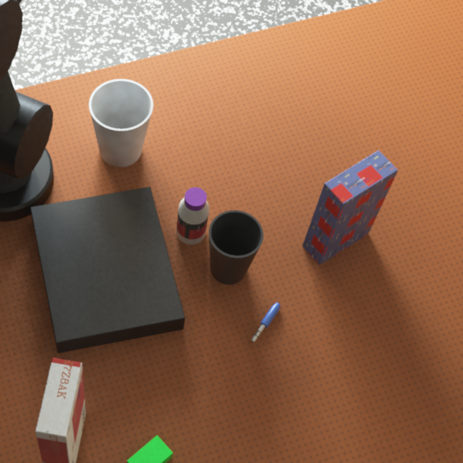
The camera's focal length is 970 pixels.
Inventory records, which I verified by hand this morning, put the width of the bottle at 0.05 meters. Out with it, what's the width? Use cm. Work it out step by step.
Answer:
Physical size ≈ 5.0 cm, as given
There's nothing to calculate: the width is 5.0 cm.
